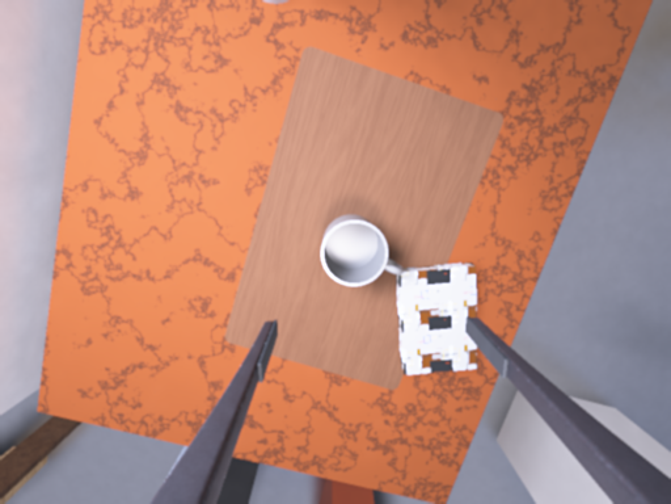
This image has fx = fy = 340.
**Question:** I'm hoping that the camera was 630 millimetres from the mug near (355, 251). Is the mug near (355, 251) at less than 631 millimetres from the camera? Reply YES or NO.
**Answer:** YES

